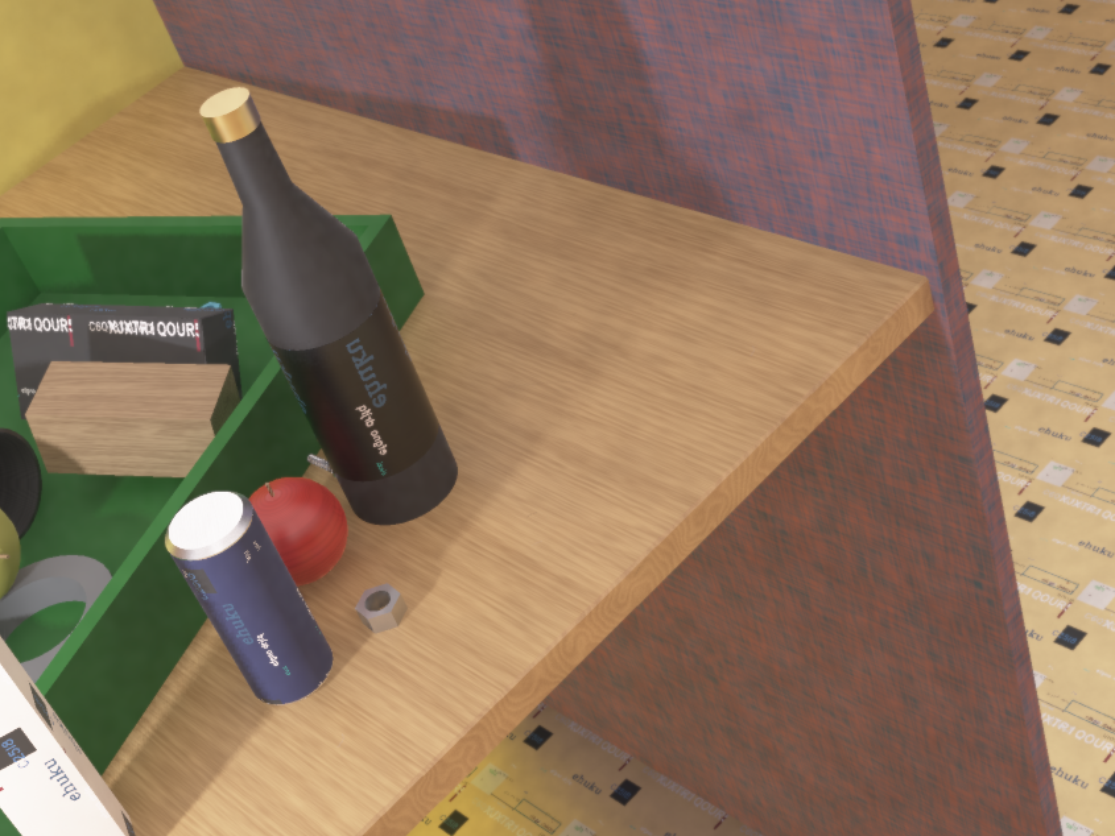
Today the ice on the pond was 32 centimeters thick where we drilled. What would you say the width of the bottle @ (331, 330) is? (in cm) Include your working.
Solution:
Depth ≈ 103.8 cm
Edges: (264, 331), (374, 276)
Size in pixels = √((374 - 264)² + (331 - 276)²) = 123 px
Focal length ≈ 1740 px
Real size = depth · size in pixels / focal length = 103.8 · 123 / 1740 = 7.3 cm
